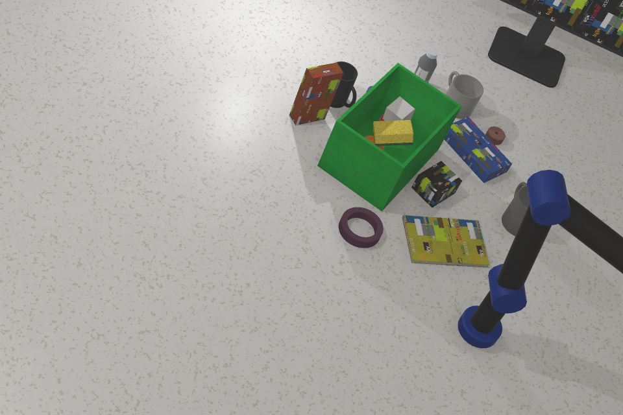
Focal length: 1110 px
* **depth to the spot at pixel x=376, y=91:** 280 cm
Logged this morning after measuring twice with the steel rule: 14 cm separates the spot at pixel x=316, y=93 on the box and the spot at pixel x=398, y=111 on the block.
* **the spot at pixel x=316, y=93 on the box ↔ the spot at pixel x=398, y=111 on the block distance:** 14 cm
